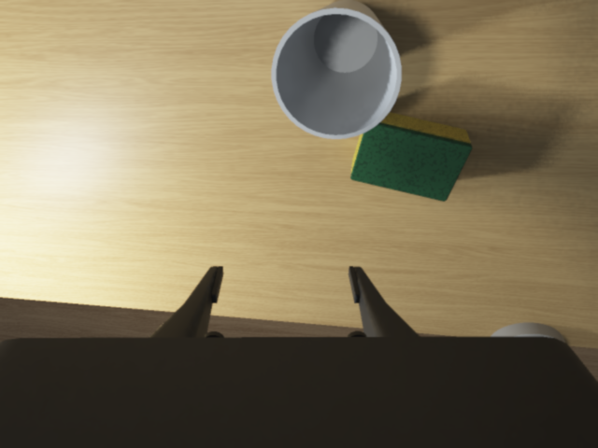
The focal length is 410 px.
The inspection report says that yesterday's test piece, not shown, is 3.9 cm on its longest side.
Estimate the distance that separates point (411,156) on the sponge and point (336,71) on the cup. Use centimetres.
~9.6 cm

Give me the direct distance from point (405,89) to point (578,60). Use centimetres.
~13.1 cm

